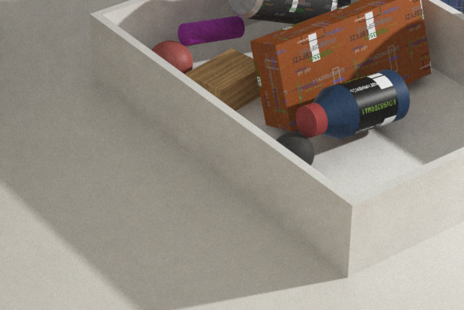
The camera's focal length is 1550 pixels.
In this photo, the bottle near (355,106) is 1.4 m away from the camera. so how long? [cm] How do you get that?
Distance: about 140.0 cm (as stated)
Opposite edges: (297, 125), (407, 88)
Span in pixels = sqrt((407 - 297)^2 + (125 - 88)^2) = 116 px
Physical span = distance * span in pixels / focal length = 140.0 * 116 / 1550 = 10.5 cm
